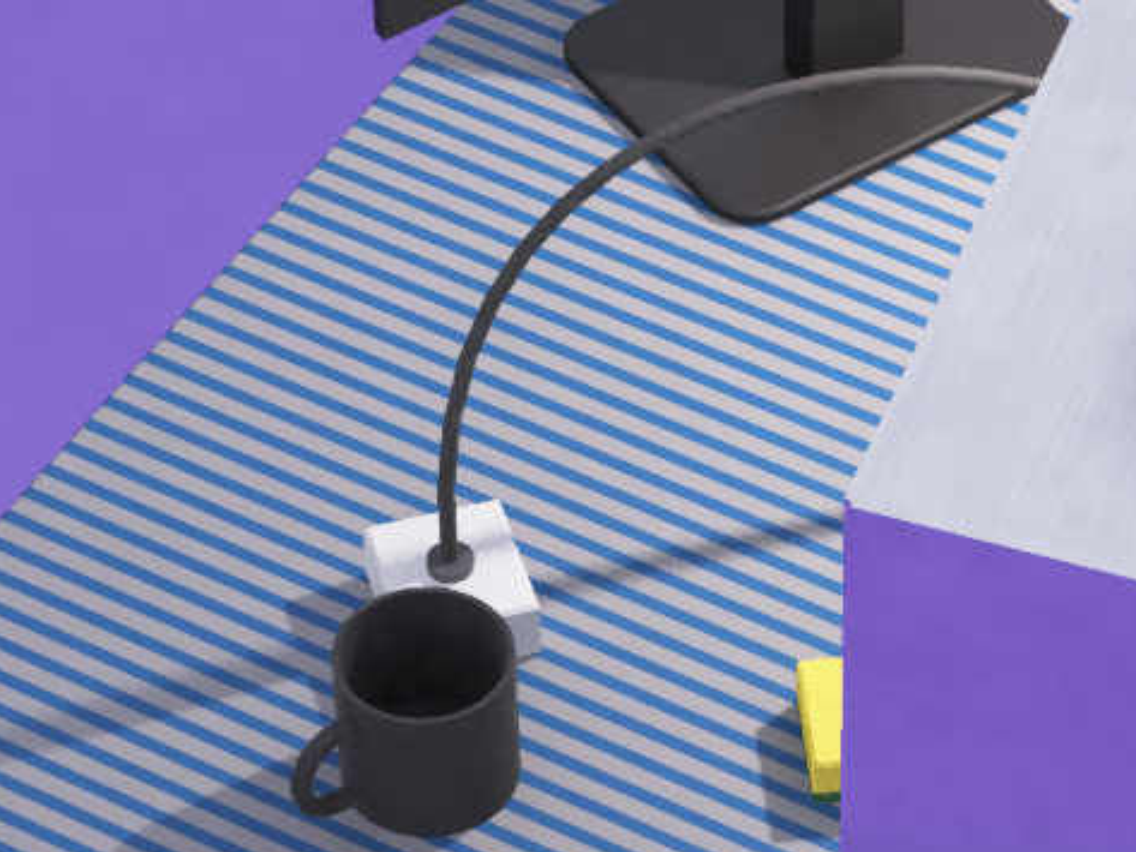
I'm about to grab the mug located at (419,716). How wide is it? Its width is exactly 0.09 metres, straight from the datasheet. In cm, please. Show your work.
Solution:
Actual size = 9.0 cm (given)
So the width is 9.0 cm.
